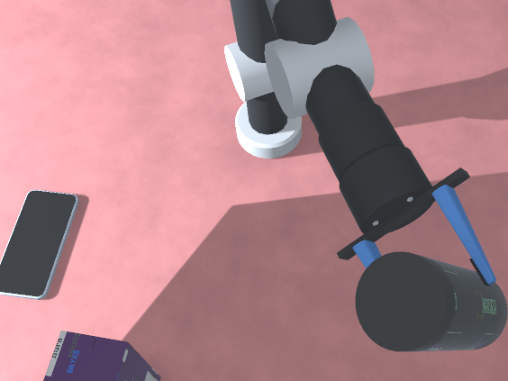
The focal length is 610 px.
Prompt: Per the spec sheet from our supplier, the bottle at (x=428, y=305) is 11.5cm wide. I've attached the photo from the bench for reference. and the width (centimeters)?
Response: 11.5 centimetres

